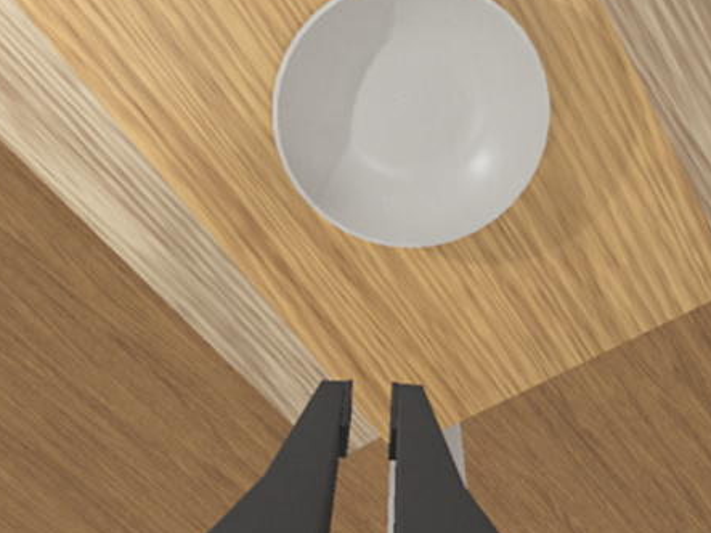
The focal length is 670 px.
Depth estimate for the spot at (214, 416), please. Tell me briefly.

182 cm.

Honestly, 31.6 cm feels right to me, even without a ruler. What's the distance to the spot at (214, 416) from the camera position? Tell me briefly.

It's about 182 cm away.

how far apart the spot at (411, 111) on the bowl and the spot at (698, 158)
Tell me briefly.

Approximately 20.3 cm.

